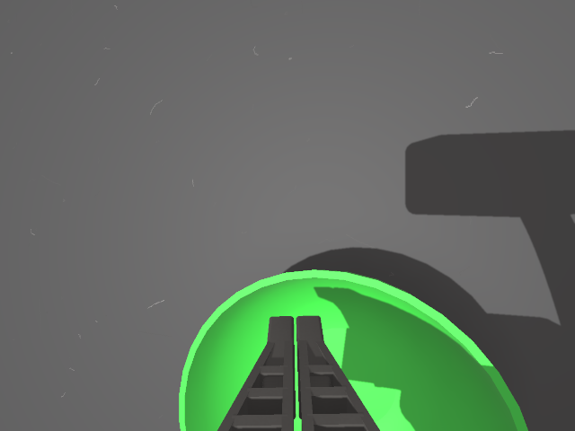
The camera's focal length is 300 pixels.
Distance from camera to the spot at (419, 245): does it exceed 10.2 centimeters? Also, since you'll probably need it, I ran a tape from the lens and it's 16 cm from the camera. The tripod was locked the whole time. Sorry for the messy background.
Yes.

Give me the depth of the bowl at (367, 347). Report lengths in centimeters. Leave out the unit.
16.6

